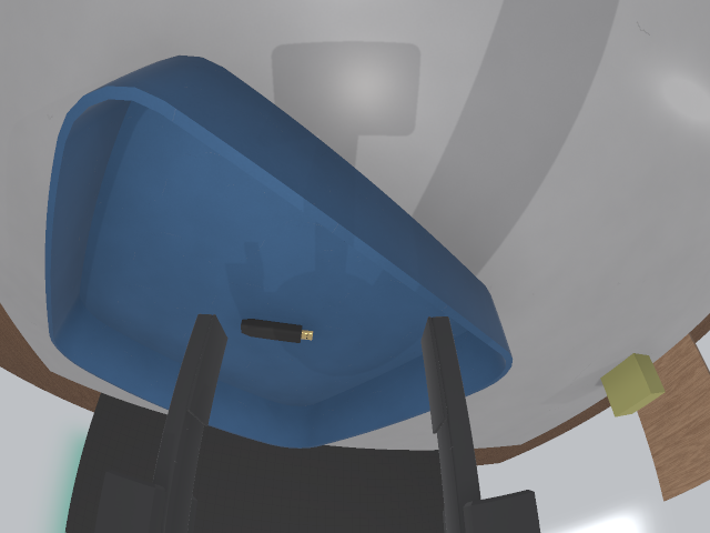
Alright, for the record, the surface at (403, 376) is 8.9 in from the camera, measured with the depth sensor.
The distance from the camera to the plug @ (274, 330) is 7.4 in.
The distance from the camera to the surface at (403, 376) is 8.9 in.
